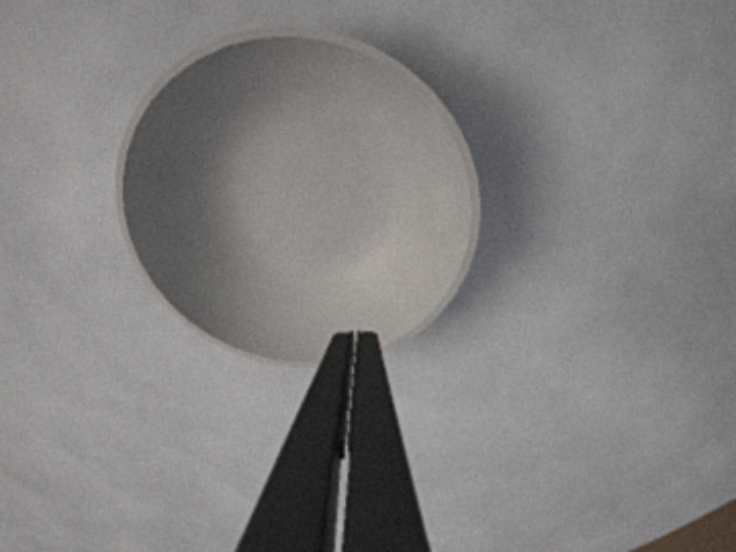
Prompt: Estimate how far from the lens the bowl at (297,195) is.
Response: Approximately 0.194 m

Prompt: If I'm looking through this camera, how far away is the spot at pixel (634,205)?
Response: Approximately 0.191 m

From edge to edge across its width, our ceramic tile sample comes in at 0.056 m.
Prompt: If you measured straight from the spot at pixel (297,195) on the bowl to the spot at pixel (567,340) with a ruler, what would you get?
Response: Approximately 0.139 m

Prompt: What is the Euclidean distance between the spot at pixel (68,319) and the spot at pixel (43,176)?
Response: Approximately 0.079 m

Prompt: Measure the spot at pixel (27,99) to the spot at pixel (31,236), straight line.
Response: Approximately 0.067 m

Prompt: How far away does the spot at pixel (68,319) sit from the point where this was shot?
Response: Approximately 0.238 m

